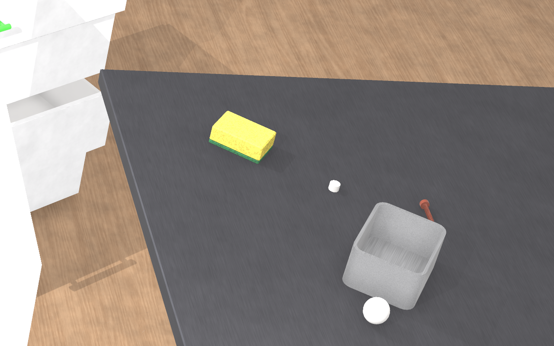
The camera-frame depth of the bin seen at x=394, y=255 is 8.3 ft.
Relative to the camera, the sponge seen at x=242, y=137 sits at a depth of 8.6 ft.
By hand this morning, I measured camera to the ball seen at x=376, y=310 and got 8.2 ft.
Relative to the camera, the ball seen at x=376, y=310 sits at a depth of 8.2 ft.
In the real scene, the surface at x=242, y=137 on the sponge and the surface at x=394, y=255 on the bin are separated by 1.1 ft, point to point.
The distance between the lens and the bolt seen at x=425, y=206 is 9.1 ft.
